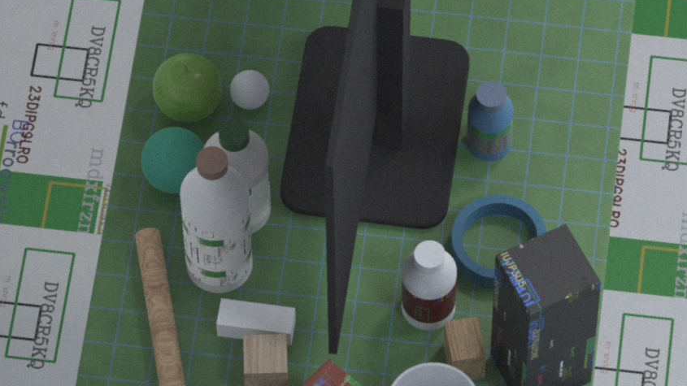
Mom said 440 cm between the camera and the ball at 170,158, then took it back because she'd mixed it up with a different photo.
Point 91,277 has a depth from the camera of 507 cm.
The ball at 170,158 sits 408 cm from the camera.
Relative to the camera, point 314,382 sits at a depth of 395 cm.
